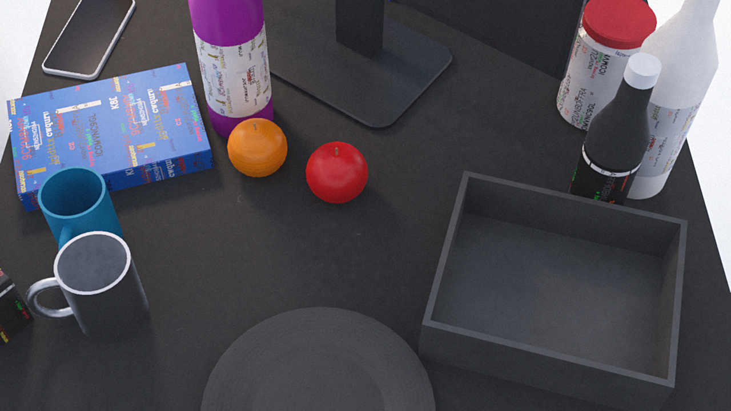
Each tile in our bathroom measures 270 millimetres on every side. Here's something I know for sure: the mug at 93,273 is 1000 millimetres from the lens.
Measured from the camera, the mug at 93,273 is 1000 millimetres away.
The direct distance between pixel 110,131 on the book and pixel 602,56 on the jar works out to 615 millimetres.
